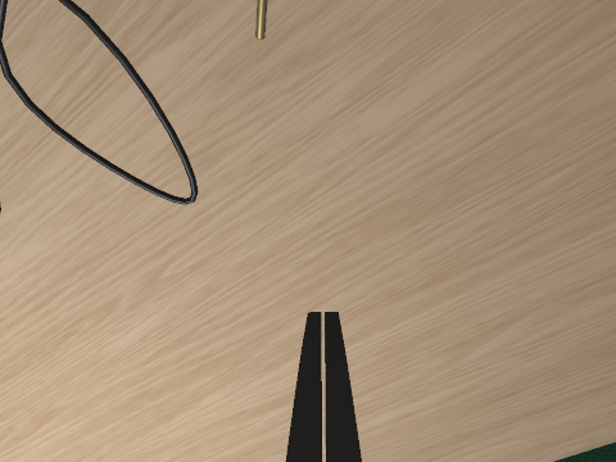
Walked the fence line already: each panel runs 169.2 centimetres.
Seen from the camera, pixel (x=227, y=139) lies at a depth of 25.9 centimetres.
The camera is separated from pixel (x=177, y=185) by 27.8 centimetres.
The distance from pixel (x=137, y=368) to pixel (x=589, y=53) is 33.6 centimetres.
